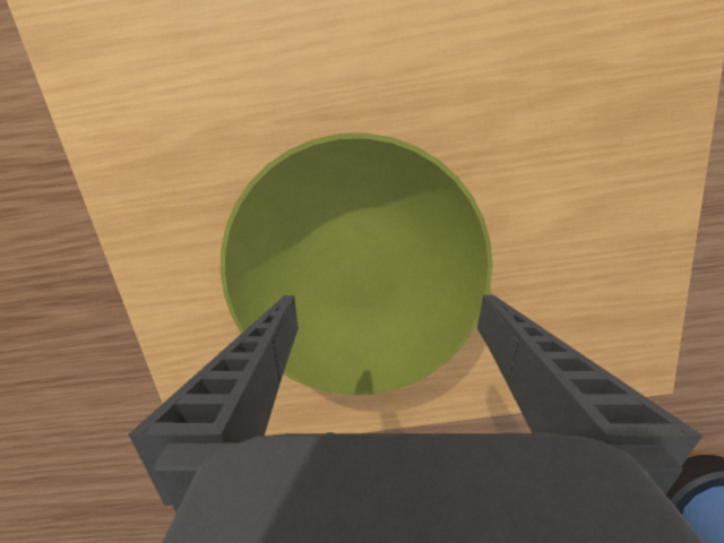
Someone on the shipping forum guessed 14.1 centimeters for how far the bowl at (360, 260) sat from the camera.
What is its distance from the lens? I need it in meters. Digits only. 0.229
